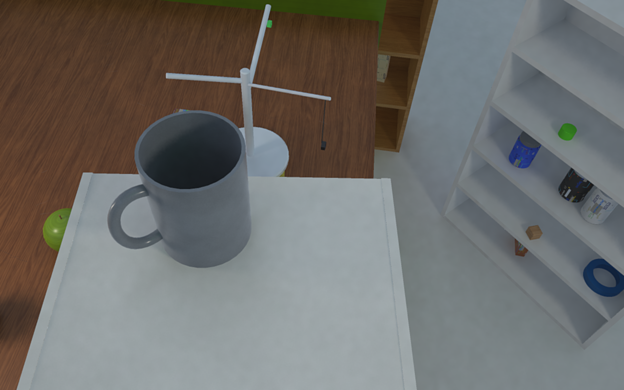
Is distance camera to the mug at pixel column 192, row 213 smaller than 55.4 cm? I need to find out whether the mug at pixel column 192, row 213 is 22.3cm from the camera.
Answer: yes
